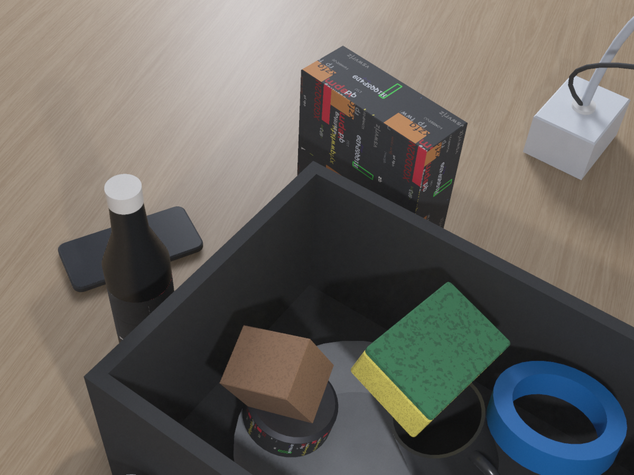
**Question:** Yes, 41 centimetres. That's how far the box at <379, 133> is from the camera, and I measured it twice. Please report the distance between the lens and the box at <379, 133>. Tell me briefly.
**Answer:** From what you told me, 41 centimetres.

